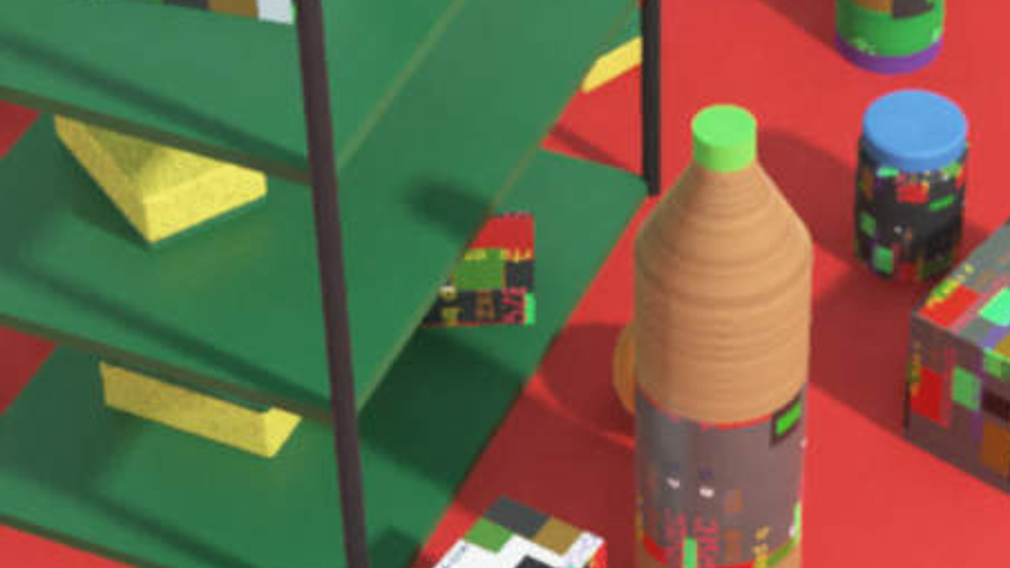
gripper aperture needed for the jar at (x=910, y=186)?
0.06 m.
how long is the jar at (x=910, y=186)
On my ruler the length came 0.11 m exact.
0.11 m.
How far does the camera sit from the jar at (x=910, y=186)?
1.91 m.
